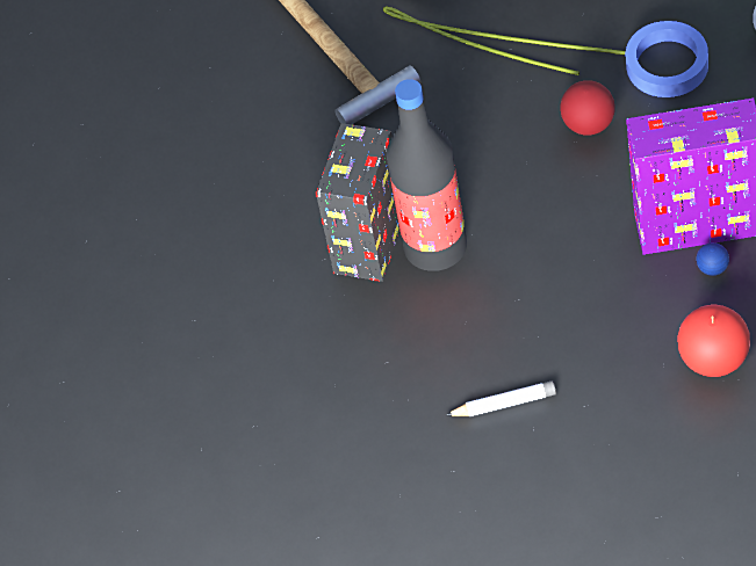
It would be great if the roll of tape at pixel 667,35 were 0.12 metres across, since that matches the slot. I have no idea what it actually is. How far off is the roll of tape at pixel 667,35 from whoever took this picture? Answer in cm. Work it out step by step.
True span ≈ 10.0 cm
Edges: (626, 59), (707, 59)
Apparent span = 707 - 626 = 81 px
Focal length ≈ 3130 px
Distance = focal length * true span / apparent span = 3130 * 10.0 / 81 = 386.4 cm
